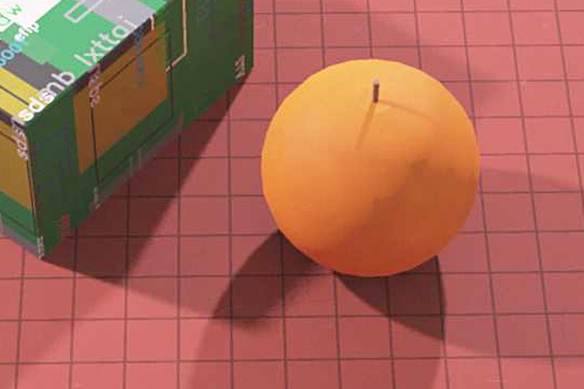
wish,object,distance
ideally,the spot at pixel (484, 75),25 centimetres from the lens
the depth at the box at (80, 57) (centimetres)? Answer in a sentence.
The box at (80, 57) sits about 83.6 centimetres away.
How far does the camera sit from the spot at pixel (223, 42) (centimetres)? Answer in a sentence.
It's roughly 90.8 centimetres from the lens.
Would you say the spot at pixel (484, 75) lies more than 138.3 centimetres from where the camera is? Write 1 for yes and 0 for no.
0
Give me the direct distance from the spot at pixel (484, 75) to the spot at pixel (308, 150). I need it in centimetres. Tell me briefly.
Approximately 14.1 centimetres.
